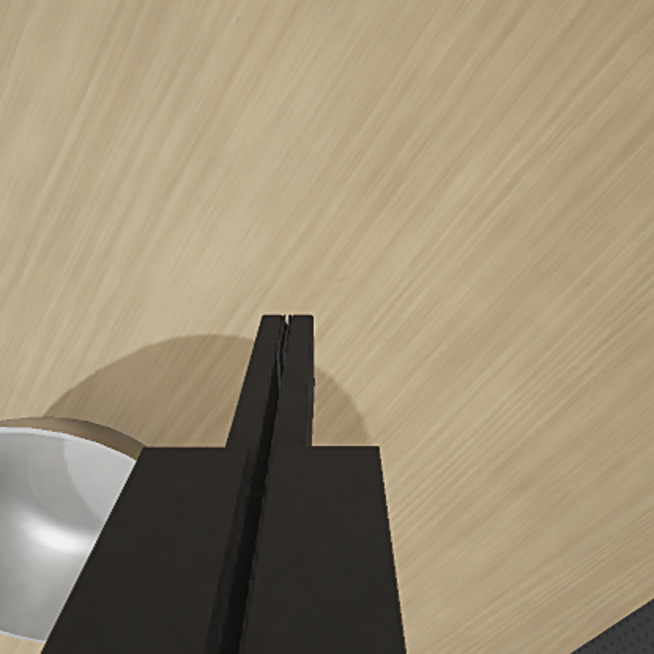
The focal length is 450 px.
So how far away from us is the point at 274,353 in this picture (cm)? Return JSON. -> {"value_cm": 9.3}
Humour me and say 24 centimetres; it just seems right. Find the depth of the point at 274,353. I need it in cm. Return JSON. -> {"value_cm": 9.3}
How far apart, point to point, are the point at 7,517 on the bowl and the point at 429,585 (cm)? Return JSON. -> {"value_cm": 29.4}
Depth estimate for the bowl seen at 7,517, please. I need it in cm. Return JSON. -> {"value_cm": 29.9}
